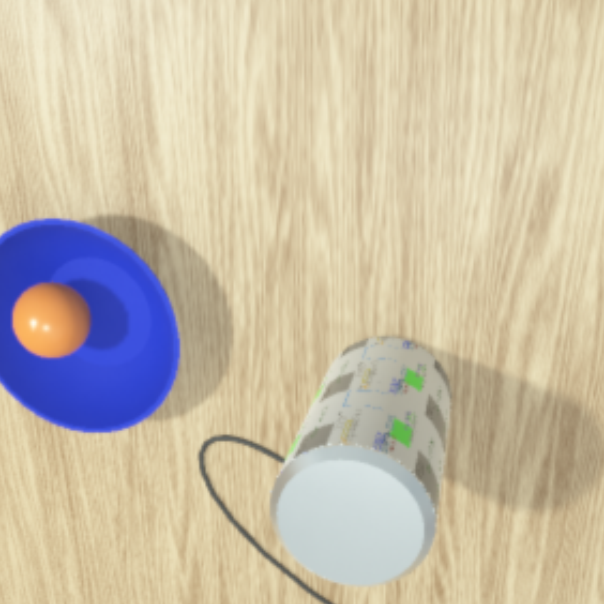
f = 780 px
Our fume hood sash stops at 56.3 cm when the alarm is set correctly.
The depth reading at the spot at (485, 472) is 41.2 cm.
